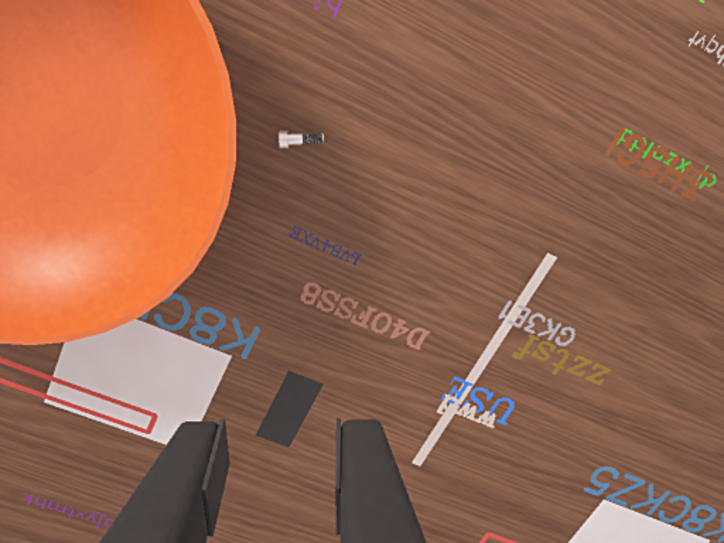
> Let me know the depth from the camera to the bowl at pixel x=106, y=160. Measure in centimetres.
29 centimetres.
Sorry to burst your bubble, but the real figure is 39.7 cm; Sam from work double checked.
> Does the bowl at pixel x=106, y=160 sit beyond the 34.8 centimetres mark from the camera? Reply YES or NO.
YES.
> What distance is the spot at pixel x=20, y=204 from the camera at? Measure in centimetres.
40.6 centimetres.
